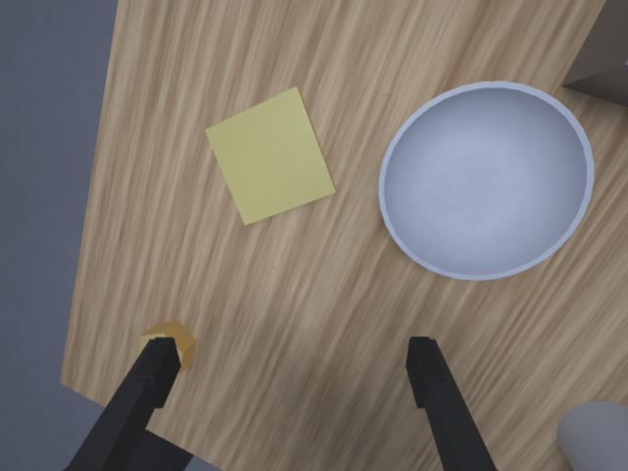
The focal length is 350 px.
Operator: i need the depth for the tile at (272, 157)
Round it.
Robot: Around 23 cm.
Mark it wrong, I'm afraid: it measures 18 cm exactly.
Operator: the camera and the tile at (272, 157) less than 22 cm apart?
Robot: Yes.
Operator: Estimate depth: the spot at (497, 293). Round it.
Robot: Around 18 cm.
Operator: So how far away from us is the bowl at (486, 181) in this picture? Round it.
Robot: Around 16 cm.
